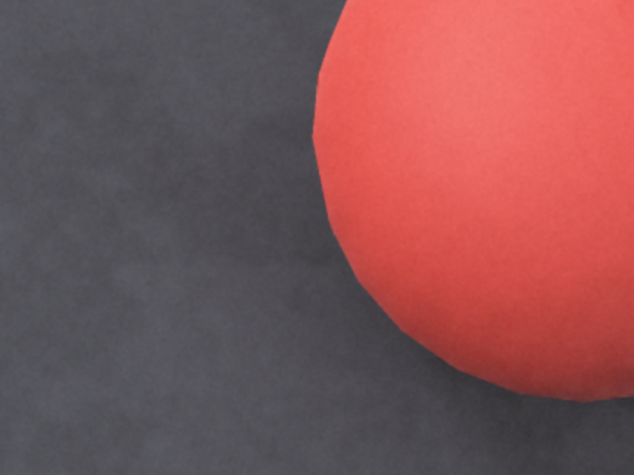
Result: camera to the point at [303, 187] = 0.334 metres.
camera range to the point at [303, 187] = 0.334 metres
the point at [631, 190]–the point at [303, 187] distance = 0.078 metres
